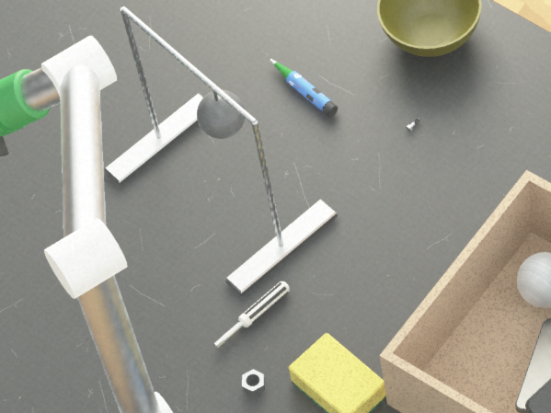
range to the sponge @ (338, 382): 2.89 metres.
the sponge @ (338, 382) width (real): 0.07 metres.
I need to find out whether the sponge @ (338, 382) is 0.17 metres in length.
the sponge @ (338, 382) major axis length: 0.11 metres.
